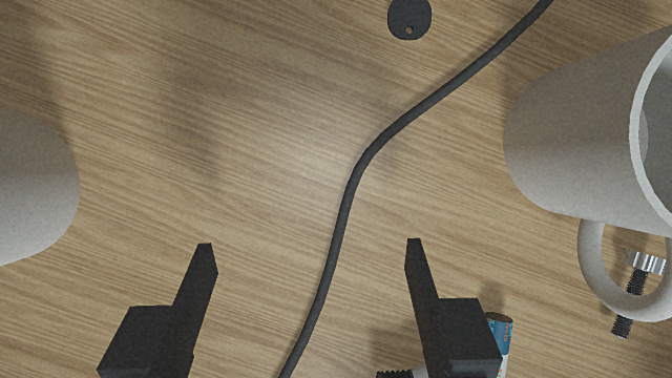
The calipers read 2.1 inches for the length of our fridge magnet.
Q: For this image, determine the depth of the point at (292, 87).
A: 7.7 inches
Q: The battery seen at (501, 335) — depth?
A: 7.7 inches
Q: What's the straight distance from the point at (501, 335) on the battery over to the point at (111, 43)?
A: 9.5 inches
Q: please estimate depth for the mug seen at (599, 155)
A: 5.3 inches
